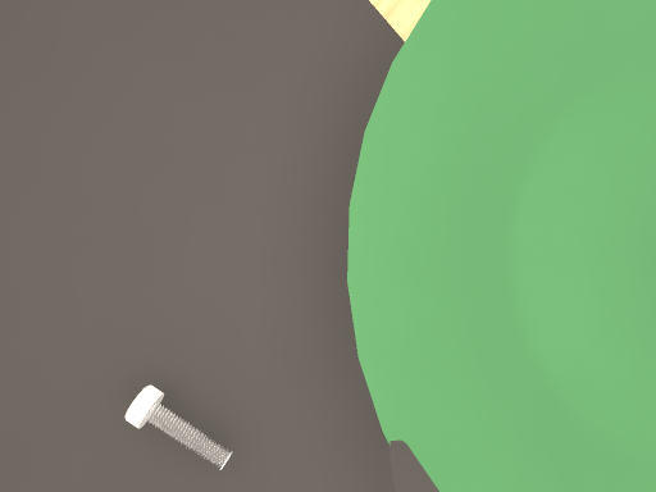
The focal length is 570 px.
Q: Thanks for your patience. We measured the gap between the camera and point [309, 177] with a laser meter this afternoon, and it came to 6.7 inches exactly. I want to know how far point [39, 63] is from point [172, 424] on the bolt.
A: 4.6 inches.
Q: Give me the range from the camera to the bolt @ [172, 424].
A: 6.2 inches.
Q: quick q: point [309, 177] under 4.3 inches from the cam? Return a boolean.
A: False
